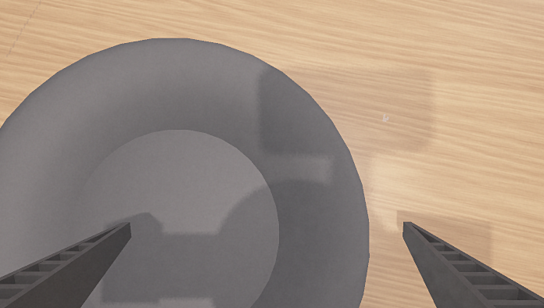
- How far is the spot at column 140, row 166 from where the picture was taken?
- 15.6 cm
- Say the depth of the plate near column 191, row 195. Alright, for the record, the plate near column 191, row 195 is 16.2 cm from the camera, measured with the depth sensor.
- 16.2 cm
